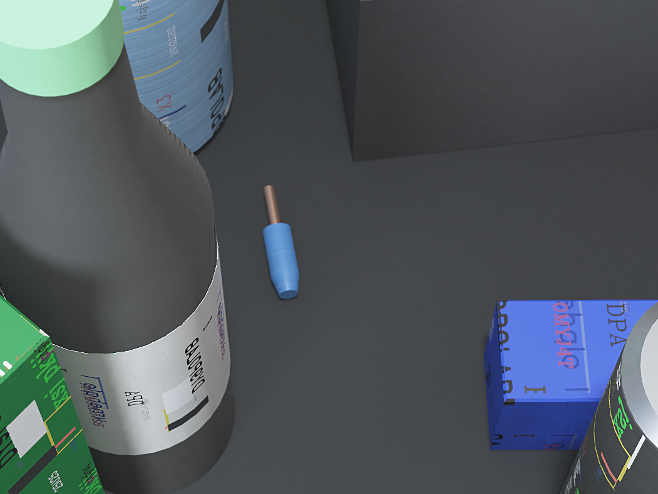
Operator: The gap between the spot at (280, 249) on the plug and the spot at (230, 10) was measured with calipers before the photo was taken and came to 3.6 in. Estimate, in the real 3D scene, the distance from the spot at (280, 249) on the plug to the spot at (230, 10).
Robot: 3.6 in
